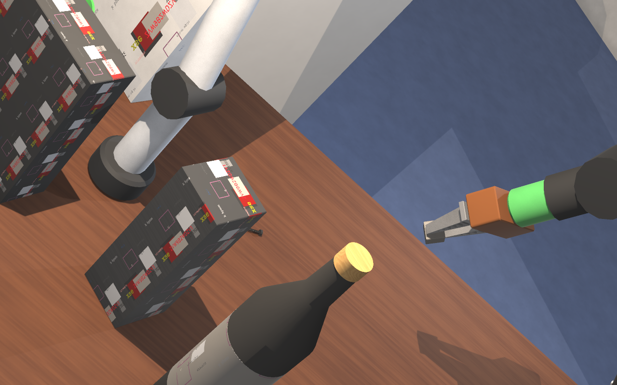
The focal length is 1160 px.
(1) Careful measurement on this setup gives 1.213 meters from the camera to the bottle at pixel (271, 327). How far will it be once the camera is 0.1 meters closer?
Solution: 1.113 meters.
